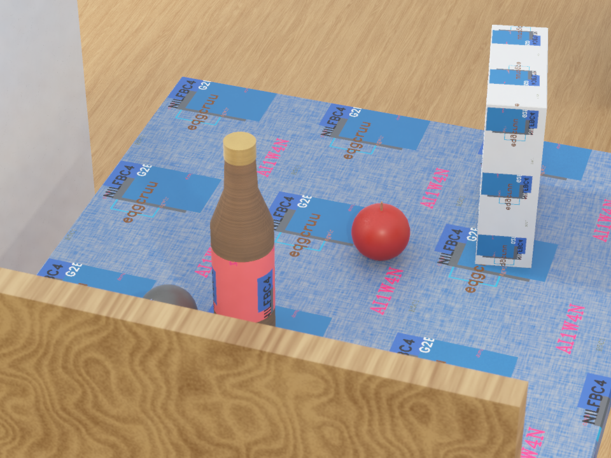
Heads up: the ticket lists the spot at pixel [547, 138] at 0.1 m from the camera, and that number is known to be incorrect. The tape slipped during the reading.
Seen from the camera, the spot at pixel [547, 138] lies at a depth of 3.6 m.
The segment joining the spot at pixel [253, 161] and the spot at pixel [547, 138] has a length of 2.1 m.
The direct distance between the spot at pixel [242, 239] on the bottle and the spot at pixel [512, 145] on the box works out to 0.3 m.
